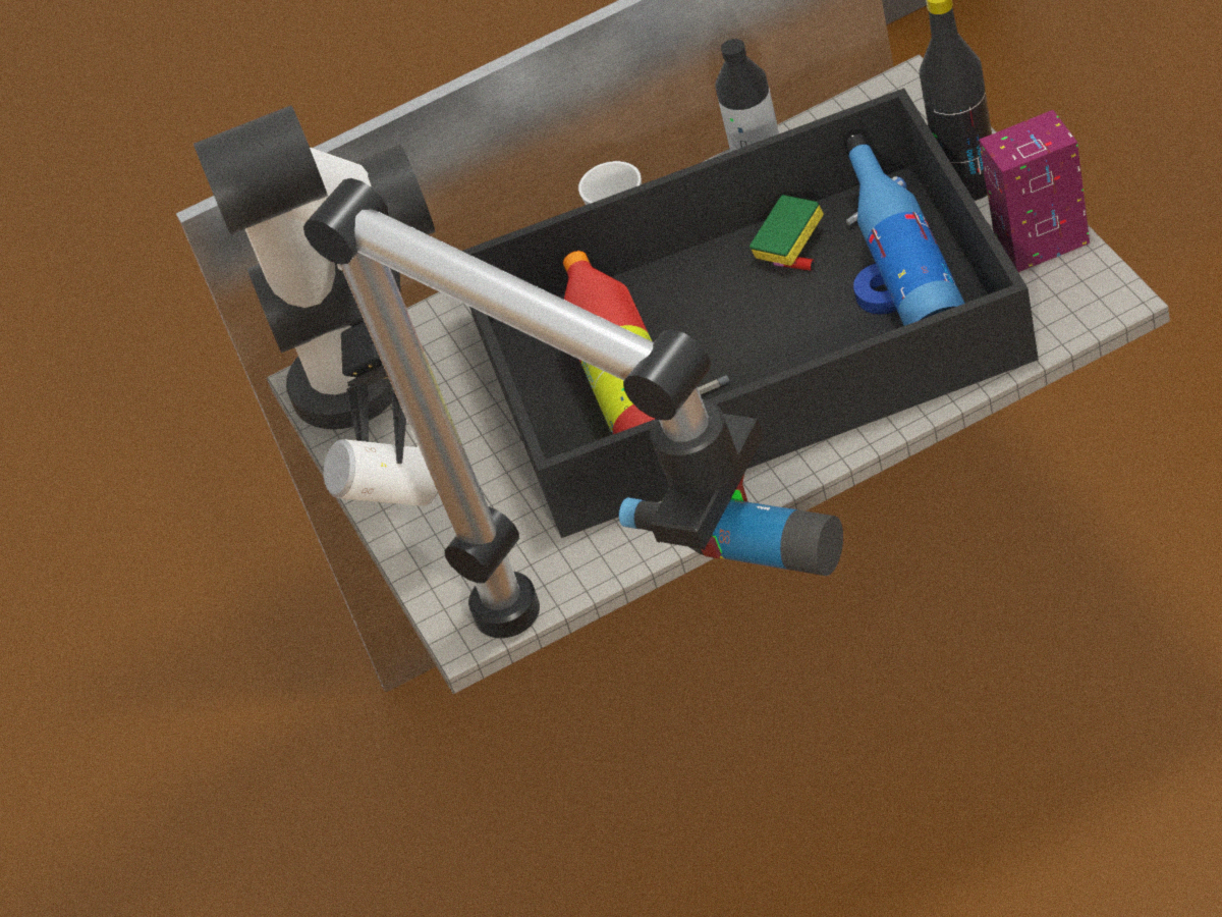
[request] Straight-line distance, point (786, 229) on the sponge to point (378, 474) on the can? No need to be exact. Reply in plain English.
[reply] About 0.7 m, straight-line.
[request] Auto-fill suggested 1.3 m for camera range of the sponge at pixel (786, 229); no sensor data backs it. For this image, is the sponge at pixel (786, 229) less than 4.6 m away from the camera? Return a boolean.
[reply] true
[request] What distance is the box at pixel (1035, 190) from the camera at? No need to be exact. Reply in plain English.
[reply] The box at pixel (1035, 190) sits about 3.4 m away.
